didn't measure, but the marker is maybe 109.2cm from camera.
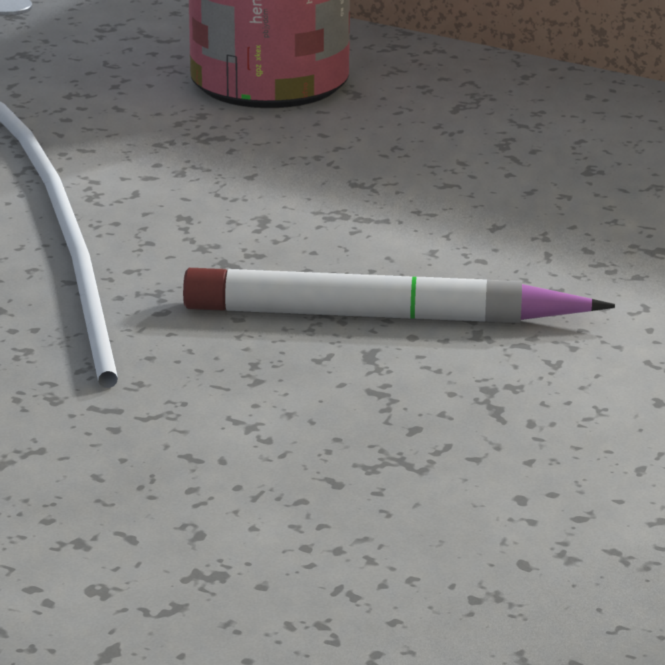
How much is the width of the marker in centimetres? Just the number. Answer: 1.4
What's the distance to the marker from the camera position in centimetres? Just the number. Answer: 71.9
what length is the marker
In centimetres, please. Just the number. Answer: 14.1
